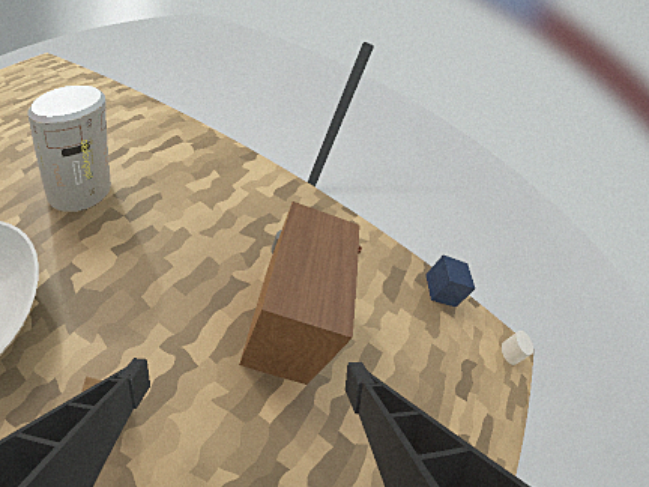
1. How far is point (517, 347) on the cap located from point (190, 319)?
13.6 inches
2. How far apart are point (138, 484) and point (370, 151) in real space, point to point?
103.9 inches
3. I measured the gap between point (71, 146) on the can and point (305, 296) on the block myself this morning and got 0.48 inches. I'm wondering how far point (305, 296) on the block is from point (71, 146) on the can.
0.48 inches can't be right. It looks like about 9.1 inches.
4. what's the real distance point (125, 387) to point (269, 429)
4.8 inches
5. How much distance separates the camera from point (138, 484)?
6 inches
